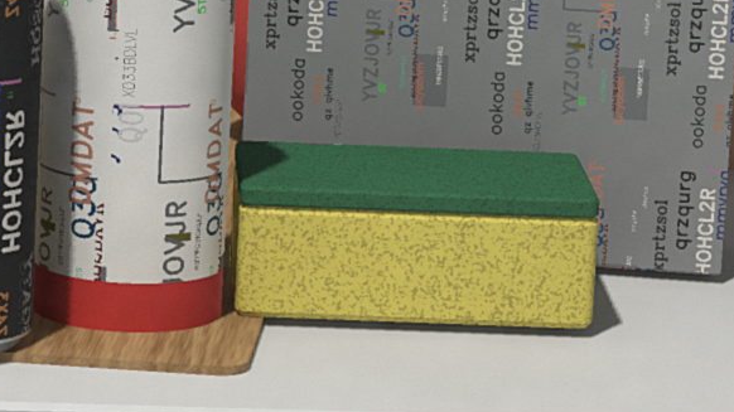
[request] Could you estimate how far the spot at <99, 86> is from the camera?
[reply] 1.31 meters
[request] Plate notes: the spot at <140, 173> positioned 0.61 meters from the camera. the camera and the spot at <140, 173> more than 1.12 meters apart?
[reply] no
